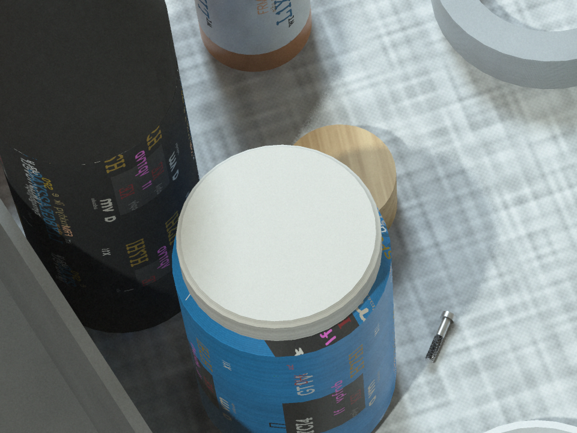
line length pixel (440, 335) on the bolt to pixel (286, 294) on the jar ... 14.7 cm
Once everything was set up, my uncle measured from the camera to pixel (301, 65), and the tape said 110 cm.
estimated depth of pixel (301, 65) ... 110 cm
